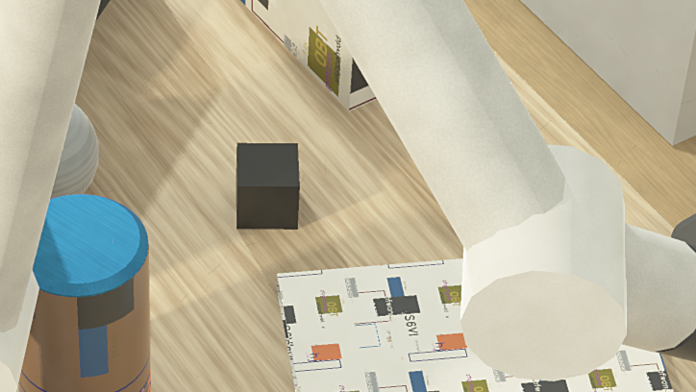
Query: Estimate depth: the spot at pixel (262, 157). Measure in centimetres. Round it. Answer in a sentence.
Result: The z-distance from the camera to the spot at pixel (262, 157) is 128 centimetres.
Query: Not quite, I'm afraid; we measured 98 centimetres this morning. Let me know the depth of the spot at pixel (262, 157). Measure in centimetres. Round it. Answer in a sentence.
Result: In camera coordinates, the spot at pixel (262, 157) has a depth of 98 centimetres.
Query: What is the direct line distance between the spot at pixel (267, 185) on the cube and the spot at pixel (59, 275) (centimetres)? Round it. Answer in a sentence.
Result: The Euclidean distance from the spot at pixel (267, 185) on the cube to the spot at pixel (59, 275) measures 15 centimetres.
